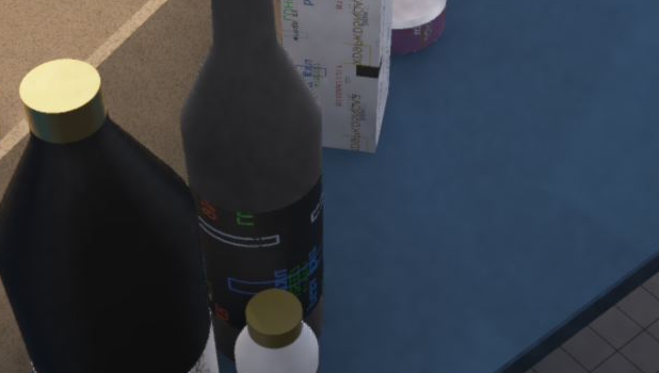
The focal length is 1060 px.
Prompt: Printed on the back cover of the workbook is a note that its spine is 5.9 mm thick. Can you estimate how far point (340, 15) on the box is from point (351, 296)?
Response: 190 mm.

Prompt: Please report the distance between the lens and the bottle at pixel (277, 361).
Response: 571 mm.

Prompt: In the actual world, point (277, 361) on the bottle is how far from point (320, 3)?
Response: 259 mm.

